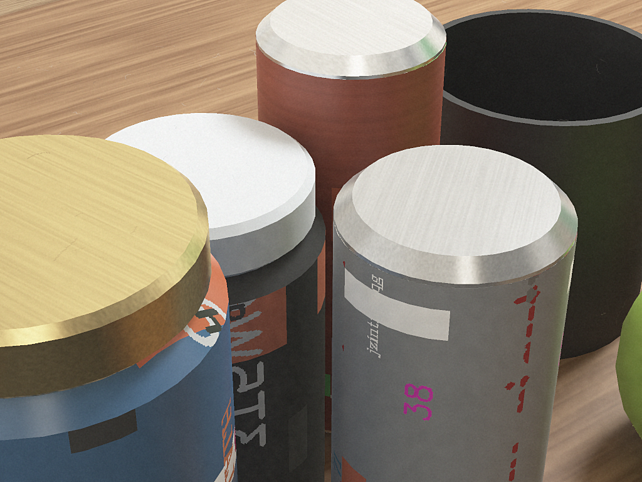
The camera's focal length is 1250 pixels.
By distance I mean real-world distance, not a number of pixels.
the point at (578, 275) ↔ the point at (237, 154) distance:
14.4 centimetres
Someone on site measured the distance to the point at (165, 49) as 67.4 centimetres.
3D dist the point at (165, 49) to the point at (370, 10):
31.9 centimetres
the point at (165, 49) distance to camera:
67.4 centimetres
